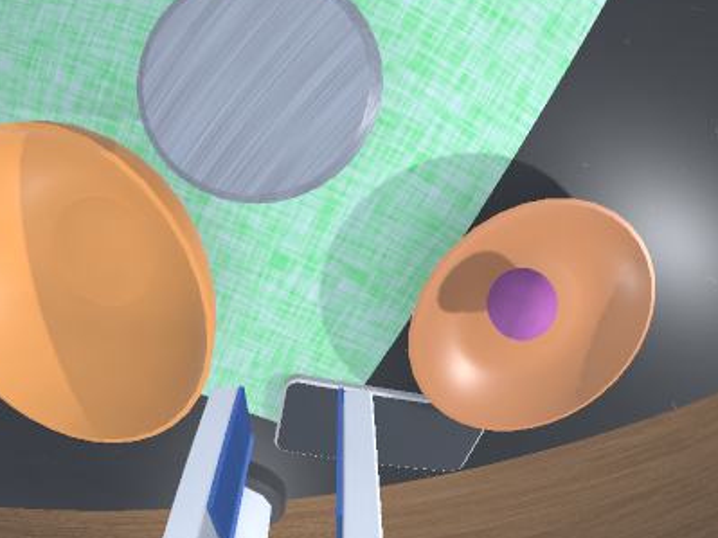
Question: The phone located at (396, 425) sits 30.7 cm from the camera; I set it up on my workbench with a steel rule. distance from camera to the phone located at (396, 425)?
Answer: 30.7 cm.

